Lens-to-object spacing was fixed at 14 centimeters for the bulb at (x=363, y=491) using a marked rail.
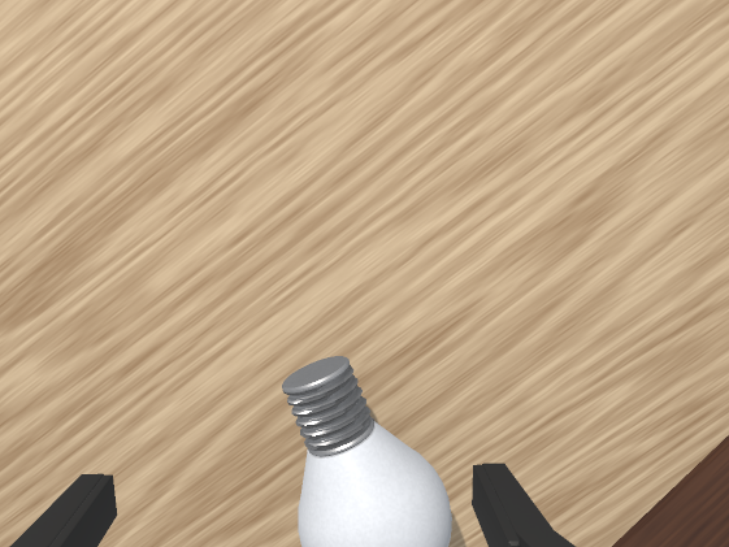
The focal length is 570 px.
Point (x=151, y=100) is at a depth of 15.9 centimeters.
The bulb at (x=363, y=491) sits 14 centimeters from the camera.
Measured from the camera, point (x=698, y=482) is 17.8 centimeters away.
